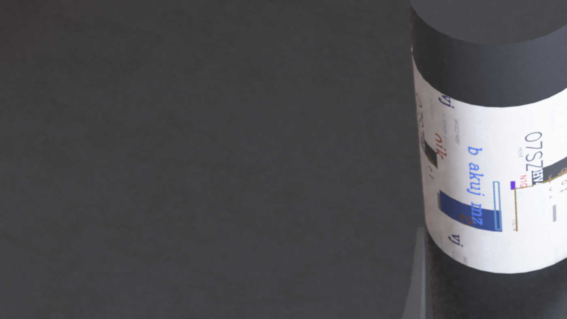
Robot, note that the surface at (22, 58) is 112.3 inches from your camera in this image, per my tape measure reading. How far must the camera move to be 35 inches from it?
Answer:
77.3 inches.
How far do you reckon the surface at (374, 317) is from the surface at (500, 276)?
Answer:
Roughly 52.5 inches.
